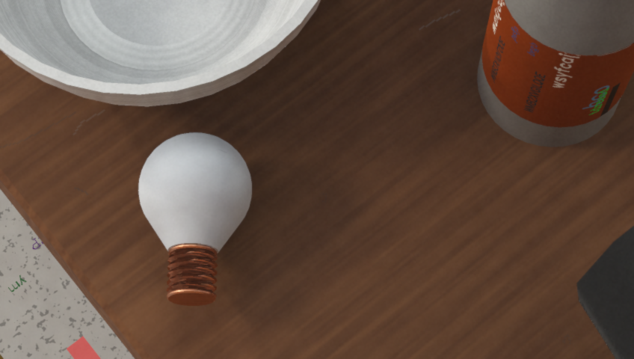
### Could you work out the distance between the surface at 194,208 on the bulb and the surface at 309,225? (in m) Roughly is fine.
About 0.04 m.

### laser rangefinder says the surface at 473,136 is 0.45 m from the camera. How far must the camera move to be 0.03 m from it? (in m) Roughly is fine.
0.42 m.

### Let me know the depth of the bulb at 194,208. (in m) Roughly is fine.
About 0.41 m.

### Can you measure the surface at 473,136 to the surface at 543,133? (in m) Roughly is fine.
About 0.02 m.

